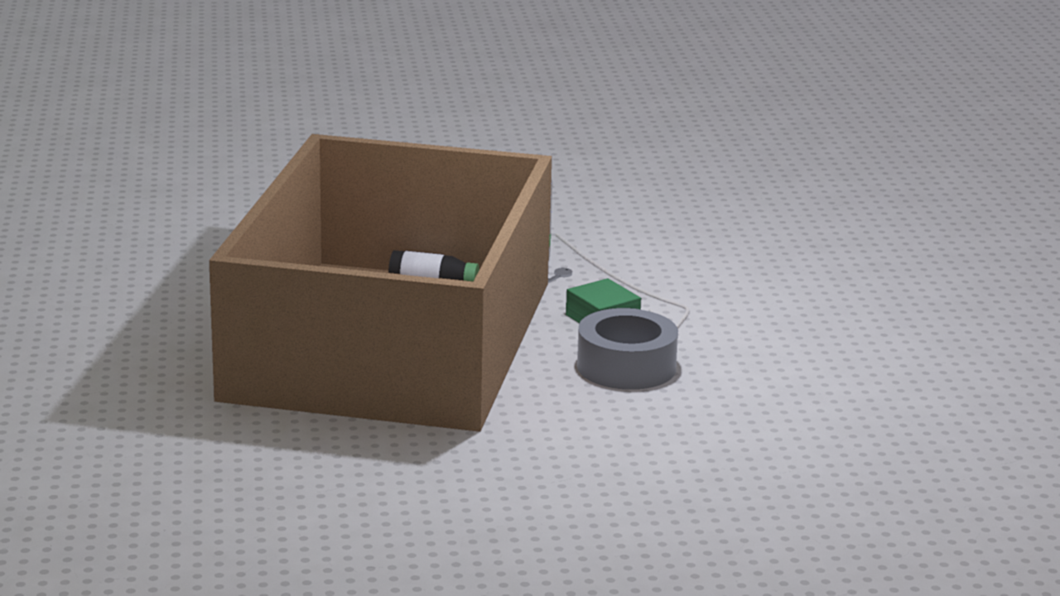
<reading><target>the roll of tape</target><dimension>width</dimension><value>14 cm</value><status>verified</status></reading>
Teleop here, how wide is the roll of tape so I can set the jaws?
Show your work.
Real span: about 14.0 cm (your figure)
There's nothing to calculate: the width is 14.0 cm.
